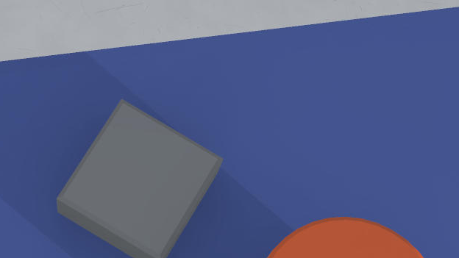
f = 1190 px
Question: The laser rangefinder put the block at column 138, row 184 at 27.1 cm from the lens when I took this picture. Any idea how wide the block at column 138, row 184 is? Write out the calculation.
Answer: Distance = 27.1 cm (given)
Opposite edges: (86, 153), (191, 216)
Span in the image = √((191 - 86)² + (216 - 153)²) = 122 px
Physical span = distance · span in the image / focal length = 27.1 · 122 / 1190 = 2.8 cm
